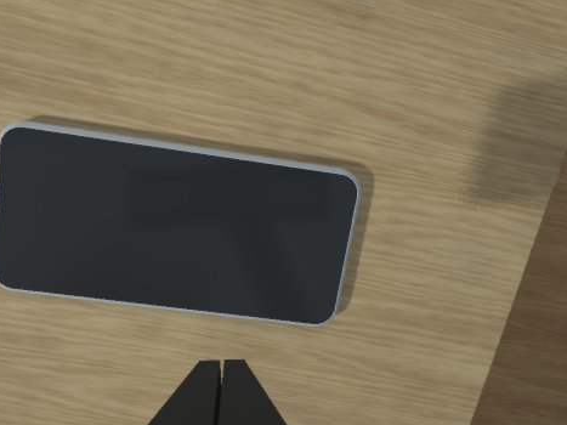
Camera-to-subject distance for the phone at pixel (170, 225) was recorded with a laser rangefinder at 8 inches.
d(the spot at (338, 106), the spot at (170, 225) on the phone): 3.5 inches
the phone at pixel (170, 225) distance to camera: 8 inches
